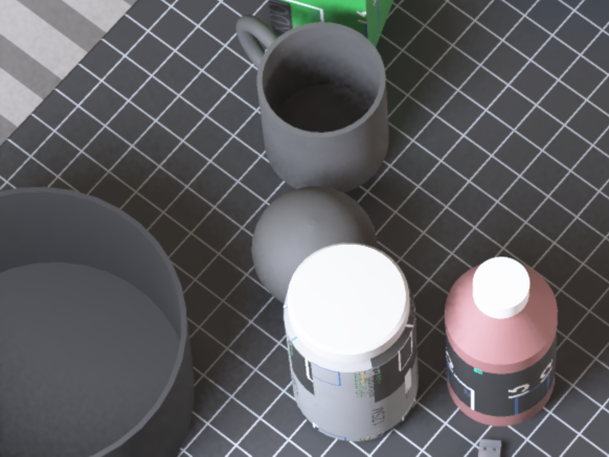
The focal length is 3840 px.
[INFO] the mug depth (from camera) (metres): 2.24
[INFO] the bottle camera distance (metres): 2.06
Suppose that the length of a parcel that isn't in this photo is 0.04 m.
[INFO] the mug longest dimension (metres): 0.1
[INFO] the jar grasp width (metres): 0.07
